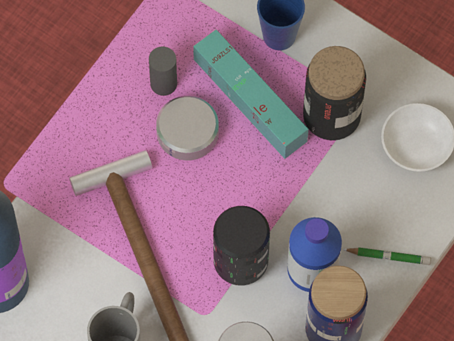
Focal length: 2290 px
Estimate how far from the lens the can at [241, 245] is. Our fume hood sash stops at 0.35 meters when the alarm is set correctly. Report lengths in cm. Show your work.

Real size ≈ 7.2 cm
Opposite edges: (213, 245), (269, 245)
Size in the image = 269 - 213 = 56 px
Distance from the camera = focal length * real size / size in the image = 2290 * 7.2 / 56 = 294.4 cm
